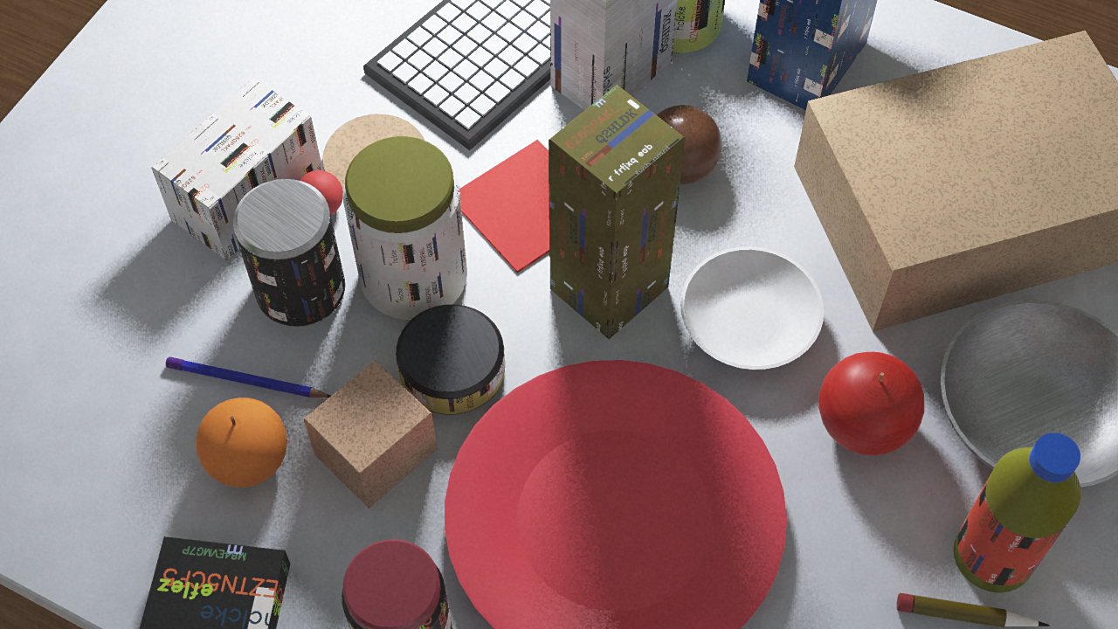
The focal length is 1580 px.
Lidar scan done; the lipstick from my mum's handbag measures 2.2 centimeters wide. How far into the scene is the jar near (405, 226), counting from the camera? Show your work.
Actual size ≈ 8.6 cm
Edge pixels: (351, 238), (462, 215)
Apparent size = √((462 − 351)² + (238 − 215)²) = 113 px
Distance = focal length × actual size ÷ apparent size = 1580 × 8.6 ÷ 113 = 120.2 cm
